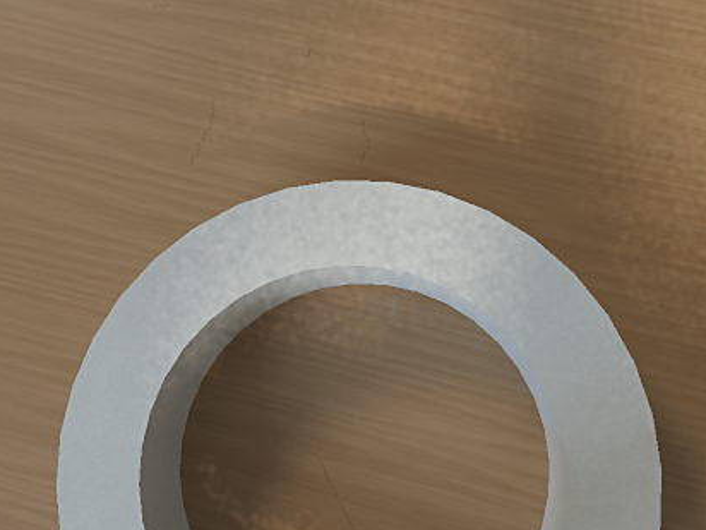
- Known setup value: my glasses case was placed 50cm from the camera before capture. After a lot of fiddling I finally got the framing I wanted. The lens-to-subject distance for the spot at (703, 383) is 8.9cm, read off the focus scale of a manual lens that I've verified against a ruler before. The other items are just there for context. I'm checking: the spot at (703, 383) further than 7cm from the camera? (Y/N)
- Y
